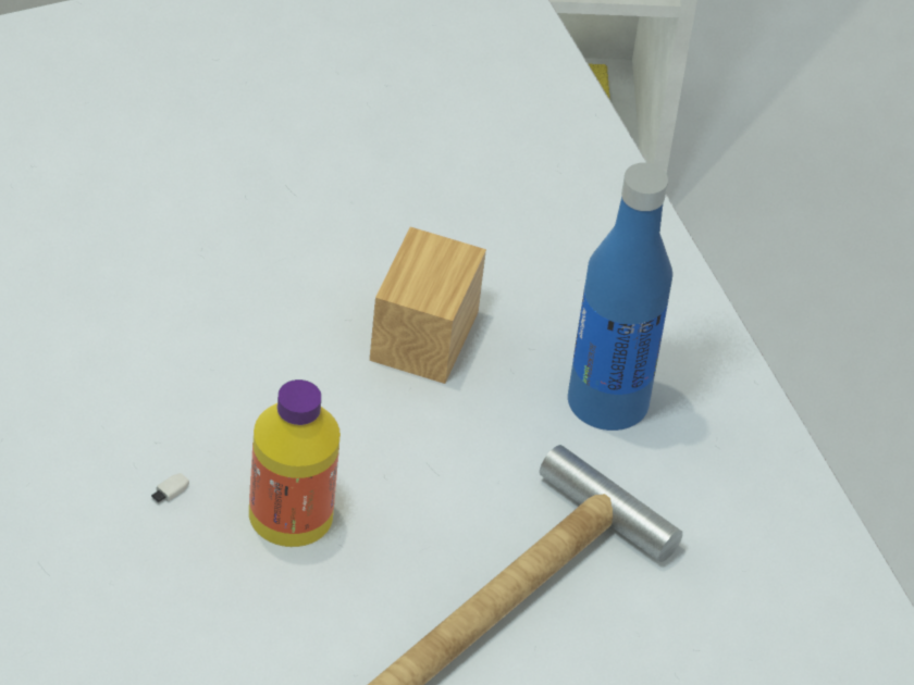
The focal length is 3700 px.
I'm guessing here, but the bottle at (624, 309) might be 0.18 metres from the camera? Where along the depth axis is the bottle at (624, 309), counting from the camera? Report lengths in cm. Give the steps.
Physical size ≈ 5.8 cm
Endpoints: (585, 289), (667, 303)
Size in pixels = sqrt((667 - 585)^2 + (303 - 289)^2) = 83 px
Distance from the camera = focal length * physical size / size in pixels = 3700 * 5.8 / 83 = 258.6 cm
